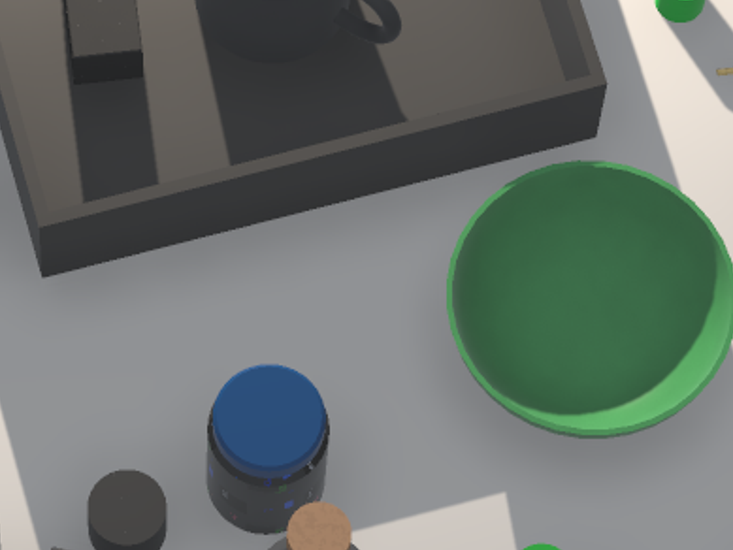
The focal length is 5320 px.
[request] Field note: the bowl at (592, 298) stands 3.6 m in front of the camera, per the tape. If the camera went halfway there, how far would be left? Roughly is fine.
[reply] 1.8 m.
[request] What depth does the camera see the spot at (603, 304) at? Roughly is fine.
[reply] 3.6 m.
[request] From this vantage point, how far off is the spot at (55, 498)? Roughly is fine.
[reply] 3.5 m.
